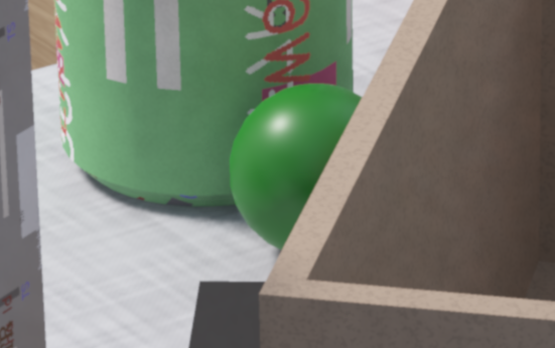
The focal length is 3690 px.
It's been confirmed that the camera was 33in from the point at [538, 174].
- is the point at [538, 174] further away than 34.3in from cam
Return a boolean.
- False
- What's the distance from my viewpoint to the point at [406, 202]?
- It's 26.8in away.
